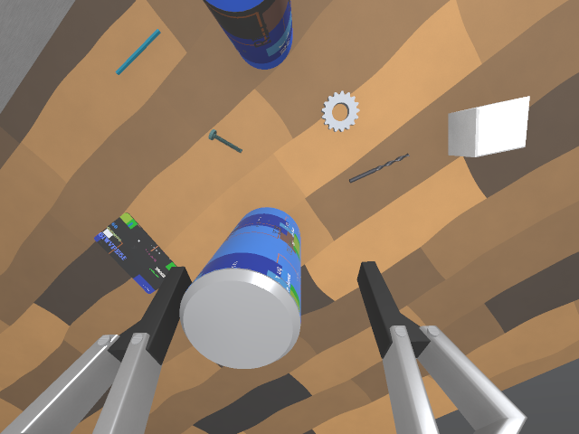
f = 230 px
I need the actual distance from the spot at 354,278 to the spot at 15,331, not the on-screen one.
435 mm.
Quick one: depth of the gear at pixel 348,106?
186 mm.
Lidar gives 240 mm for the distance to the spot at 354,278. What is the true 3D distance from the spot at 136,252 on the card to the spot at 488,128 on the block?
331 mm.
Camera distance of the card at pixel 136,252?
242 mm.
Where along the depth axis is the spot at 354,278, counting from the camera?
240 mm.
